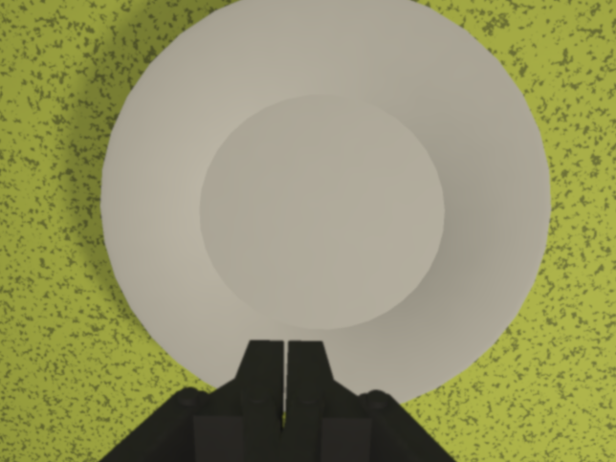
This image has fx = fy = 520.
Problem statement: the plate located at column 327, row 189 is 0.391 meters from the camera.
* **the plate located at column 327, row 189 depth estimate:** 0.391 meters
